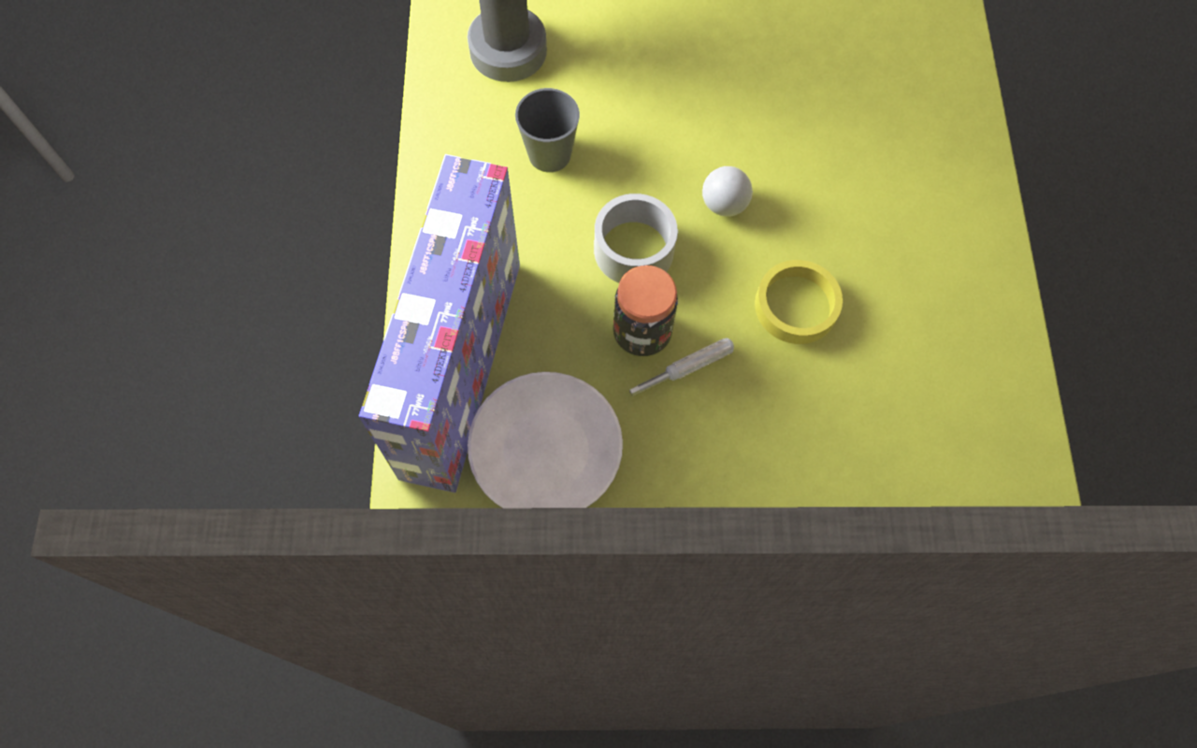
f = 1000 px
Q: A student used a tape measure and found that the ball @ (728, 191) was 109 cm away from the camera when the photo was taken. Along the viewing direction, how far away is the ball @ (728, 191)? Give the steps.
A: Distance = 109.0 cm (from the question)
So the depth is 109.0 cm.
